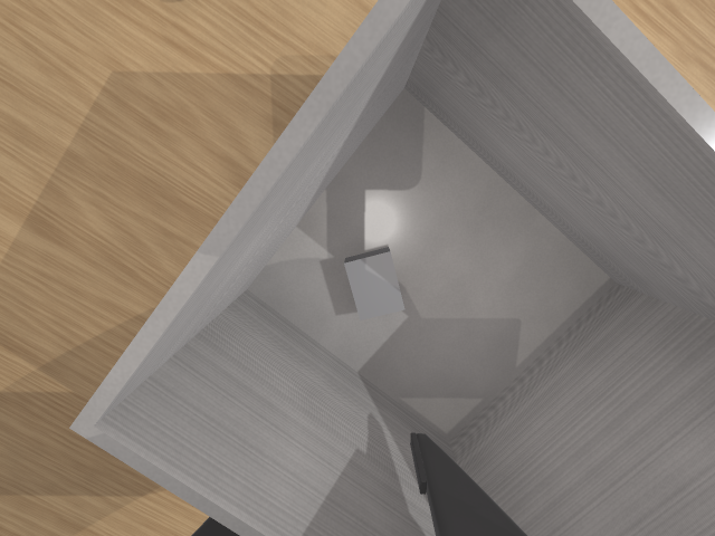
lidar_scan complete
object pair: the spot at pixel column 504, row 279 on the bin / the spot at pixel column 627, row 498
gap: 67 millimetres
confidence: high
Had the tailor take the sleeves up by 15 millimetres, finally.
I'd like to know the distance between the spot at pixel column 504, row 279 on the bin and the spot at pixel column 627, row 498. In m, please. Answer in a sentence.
It comes to 0.067 metres.
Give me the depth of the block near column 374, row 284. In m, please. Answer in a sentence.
The depth is 0.116 metres.
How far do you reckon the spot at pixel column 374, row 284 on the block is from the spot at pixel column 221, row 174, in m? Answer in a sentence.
I get 0.065 metres.
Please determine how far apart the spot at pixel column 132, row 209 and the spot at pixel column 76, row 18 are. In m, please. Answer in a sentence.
I get 0.061 metres.
